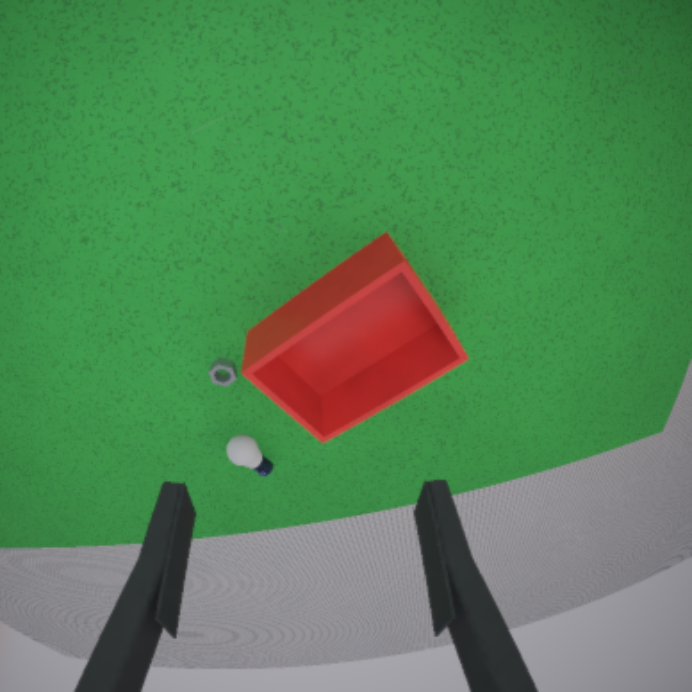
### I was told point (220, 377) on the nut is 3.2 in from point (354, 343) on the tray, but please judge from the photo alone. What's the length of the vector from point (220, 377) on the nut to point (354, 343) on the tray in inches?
3.6 in

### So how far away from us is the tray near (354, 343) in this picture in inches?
10.5 in

